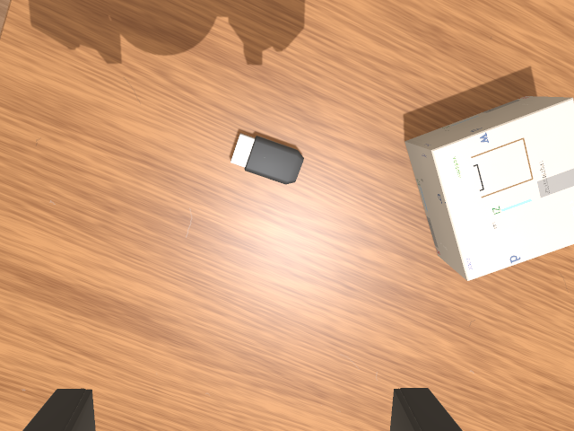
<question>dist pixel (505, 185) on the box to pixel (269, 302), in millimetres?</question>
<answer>190</answer>
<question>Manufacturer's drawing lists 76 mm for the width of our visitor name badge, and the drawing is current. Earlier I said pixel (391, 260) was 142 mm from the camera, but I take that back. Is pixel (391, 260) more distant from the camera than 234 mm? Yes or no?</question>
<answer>yes</answer>
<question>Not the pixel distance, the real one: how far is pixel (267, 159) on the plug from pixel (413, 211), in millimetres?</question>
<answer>121</answer>
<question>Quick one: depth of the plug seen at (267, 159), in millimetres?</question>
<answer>343</answer>
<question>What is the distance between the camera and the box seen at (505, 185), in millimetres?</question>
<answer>320</answer>
